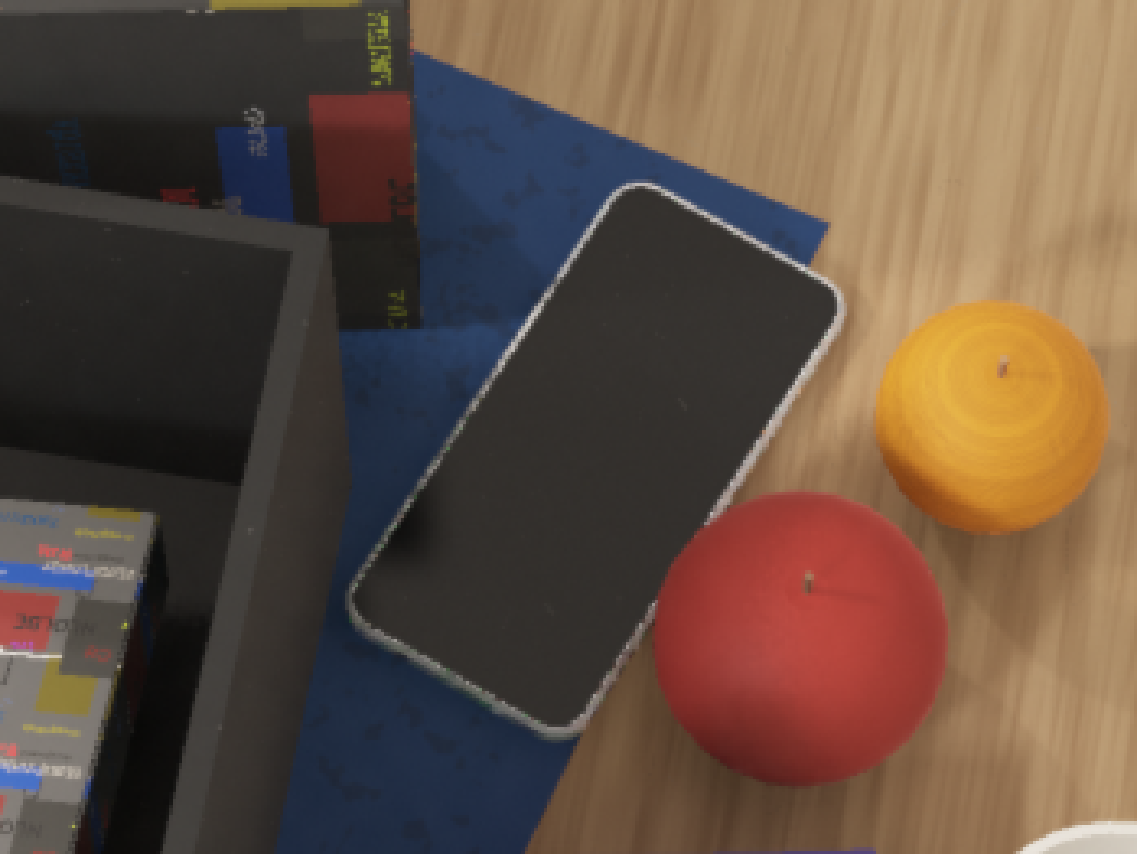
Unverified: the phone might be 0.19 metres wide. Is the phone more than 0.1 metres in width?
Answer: no
